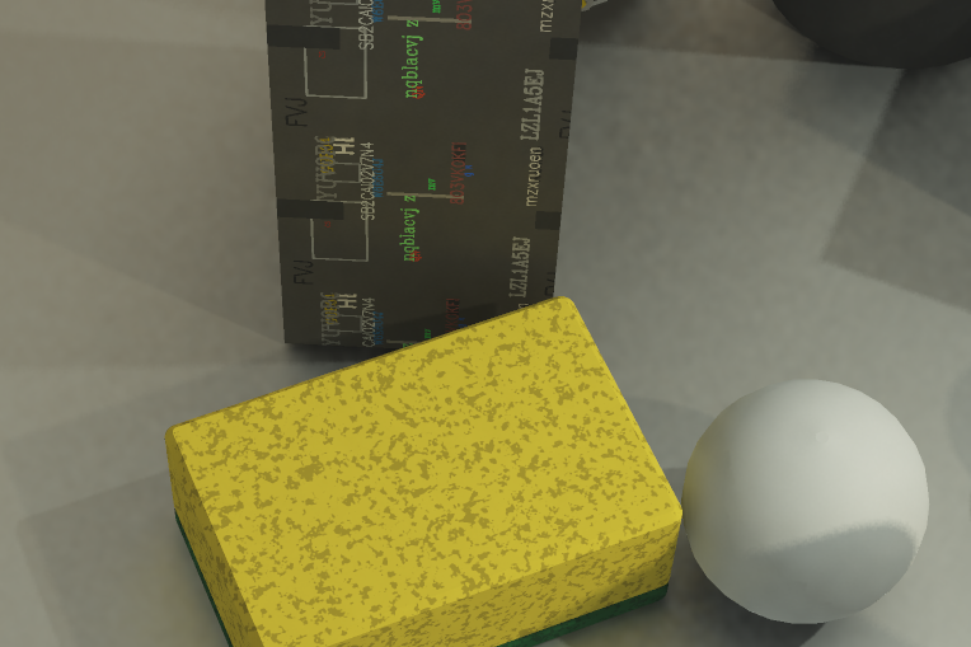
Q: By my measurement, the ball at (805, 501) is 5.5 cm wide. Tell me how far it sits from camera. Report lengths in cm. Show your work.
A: Real size = 5.5 cm (your figure)
Edge pixels: (718, 587), (892, 414)
Apparent size = √((892 − 718)² + (587 − 414)²) = 245 px
Focal length ≈ 2660 px
Distance = focal length × real size / apparent size = 2660 × 5.5 / 245 = 59.7 cm
